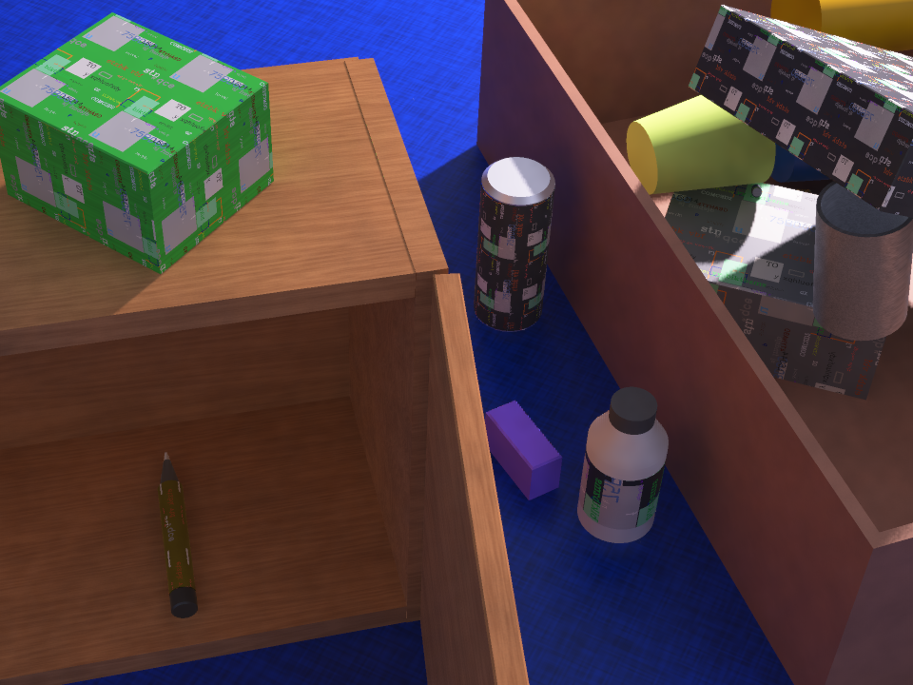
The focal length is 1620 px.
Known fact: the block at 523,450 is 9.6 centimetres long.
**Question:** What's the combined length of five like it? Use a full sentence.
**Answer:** That would be 48 centimetres.

